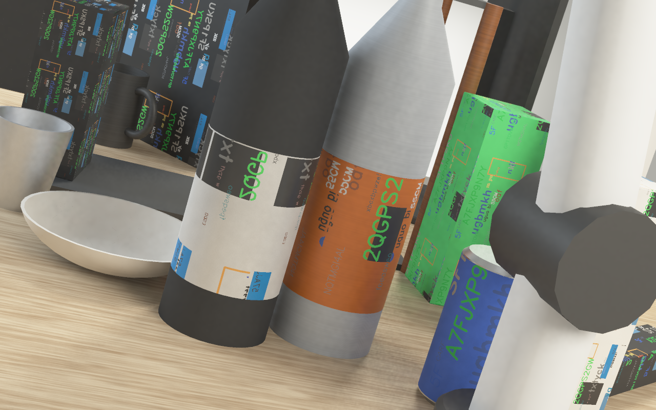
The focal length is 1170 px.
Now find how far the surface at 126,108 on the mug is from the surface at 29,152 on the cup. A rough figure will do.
35 centimetres

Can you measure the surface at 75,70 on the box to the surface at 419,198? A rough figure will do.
57 centimetres

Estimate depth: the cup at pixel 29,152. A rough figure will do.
103 centimetres

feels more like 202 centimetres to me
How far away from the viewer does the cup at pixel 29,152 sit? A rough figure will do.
103 centimetres

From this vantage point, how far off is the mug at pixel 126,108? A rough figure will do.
137 centimetres

